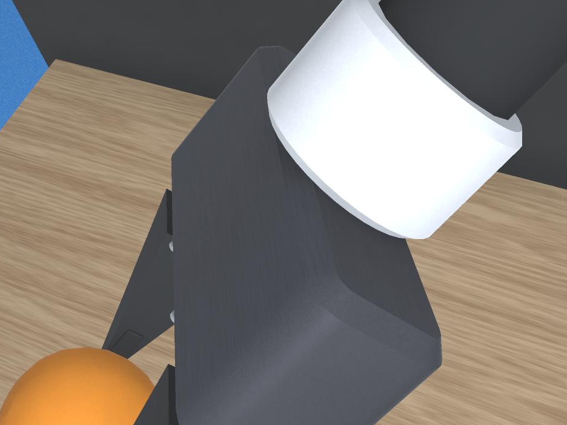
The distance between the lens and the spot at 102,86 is 0.584 m.
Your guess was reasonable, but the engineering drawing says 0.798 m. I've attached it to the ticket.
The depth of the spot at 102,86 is 0.798 m.
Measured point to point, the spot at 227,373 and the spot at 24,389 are 0.152 m apart.
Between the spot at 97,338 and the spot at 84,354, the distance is 0.247 m.
